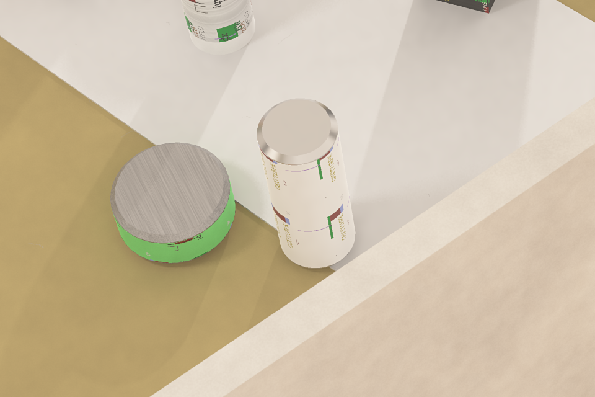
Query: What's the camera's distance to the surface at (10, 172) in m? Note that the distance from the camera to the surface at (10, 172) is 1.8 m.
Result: 1.8 m
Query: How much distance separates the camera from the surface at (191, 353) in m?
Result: 1.676 m
